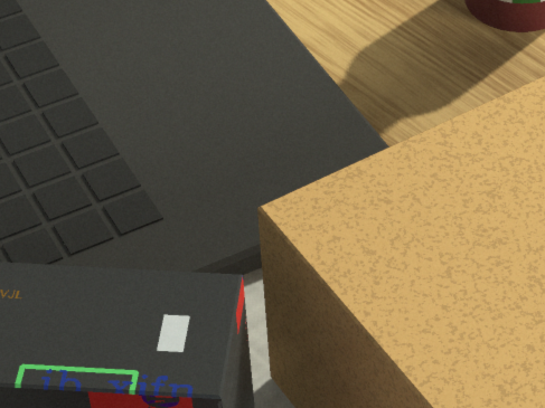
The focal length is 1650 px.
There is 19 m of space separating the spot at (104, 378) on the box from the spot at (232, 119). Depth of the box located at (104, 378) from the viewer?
~45.1 cm
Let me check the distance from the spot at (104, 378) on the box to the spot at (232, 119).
I think there's been a mix-up: it looks like 19.1 cm, not 19 m.
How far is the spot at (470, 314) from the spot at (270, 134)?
~17.7 cm
